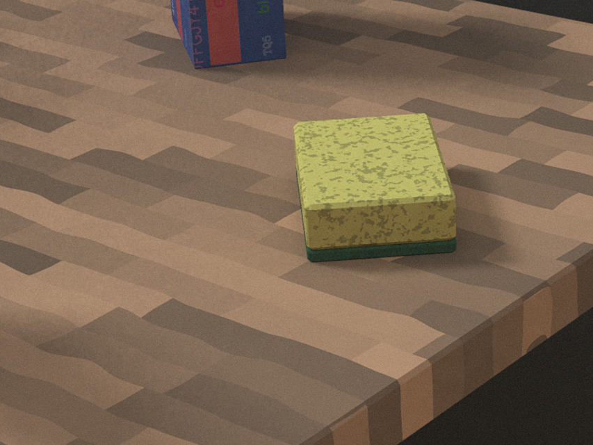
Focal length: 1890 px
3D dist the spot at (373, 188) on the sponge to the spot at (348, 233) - 0.025 m
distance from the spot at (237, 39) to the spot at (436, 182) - 0.274 m
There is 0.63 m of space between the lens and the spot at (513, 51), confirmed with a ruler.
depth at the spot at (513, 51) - 0.63 m
